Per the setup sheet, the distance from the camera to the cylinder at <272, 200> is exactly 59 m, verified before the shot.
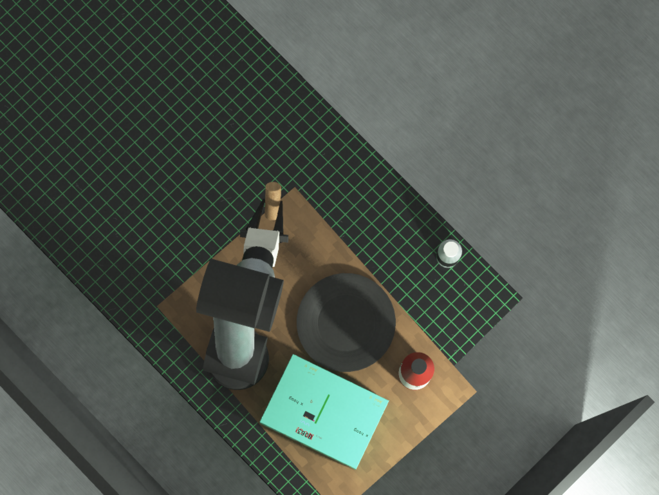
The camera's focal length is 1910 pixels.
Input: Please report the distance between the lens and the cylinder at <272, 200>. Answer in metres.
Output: I think there's been a mix-up: it looks like 3.7 m, not 59 m.
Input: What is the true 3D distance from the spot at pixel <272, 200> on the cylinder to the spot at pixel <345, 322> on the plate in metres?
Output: The distance is about 0.38 m.
